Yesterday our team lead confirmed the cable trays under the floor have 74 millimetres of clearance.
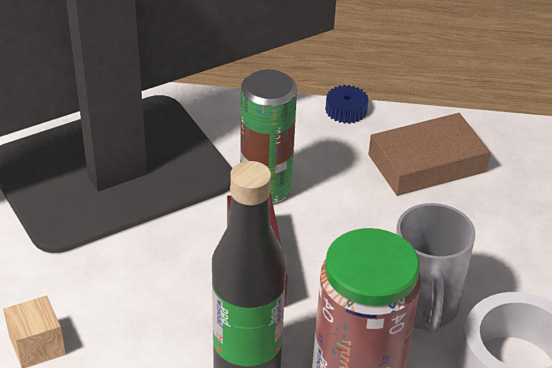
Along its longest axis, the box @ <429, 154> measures 111 millimetres.
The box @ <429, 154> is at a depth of 1176 millimetres.
